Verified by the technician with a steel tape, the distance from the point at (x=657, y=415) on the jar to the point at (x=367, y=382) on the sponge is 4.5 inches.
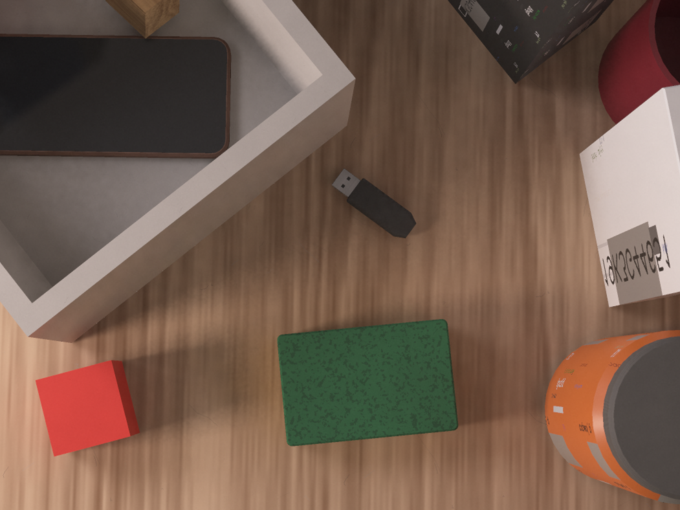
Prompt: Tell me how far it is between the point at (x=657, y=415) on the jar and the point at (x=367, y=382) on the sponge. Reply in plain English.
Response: It comes to 4.5 inches.

